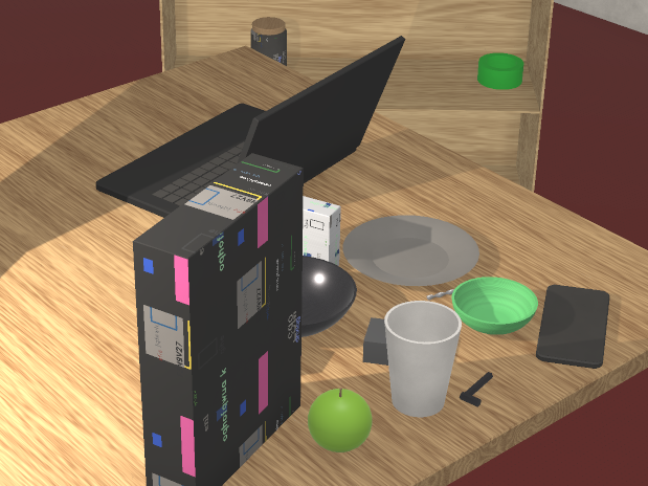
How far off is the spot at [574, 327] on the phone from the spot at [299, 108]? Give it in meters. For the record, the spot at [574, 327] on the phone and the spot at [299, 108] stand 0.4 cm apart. I think there's been a mix-up: it looks like 0.4 m, not 0.4 cm.
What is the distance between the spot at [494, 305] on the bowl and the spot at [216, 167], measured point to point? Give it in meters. roughly 0.5 m
